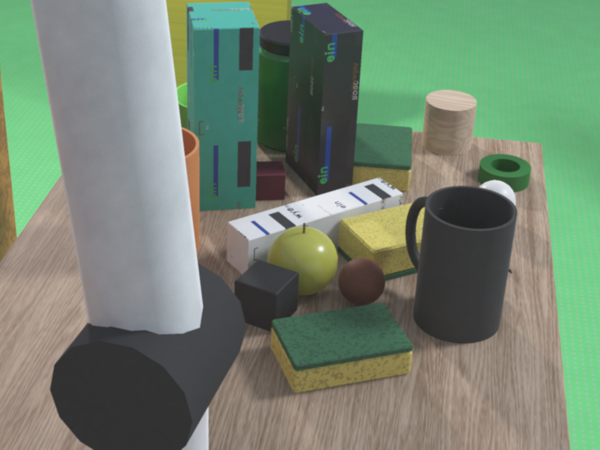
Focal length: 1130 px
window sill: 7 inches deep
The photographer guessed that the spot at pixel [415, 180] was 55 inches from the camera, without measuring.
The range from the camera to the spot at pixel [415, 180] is 49 inches.
